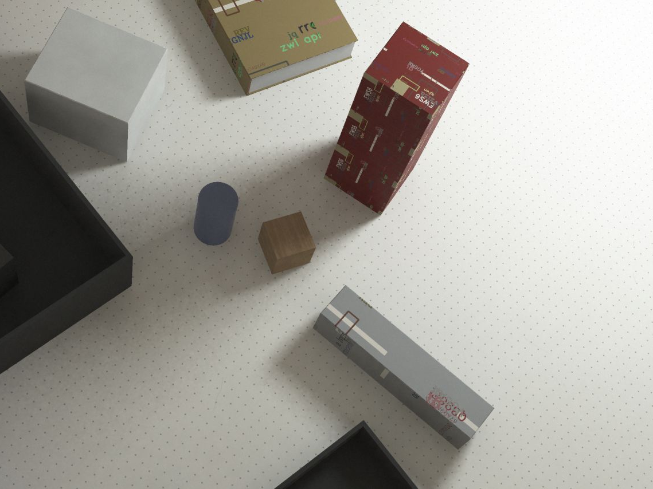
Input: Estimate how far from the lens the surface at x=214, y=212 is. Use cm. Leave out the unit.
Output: 108.5
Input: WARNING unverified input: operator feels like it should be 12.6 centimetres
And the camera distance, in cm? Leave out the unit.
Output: 108.5
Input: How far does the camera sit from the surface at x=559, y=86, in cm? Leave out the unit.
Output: 129.1
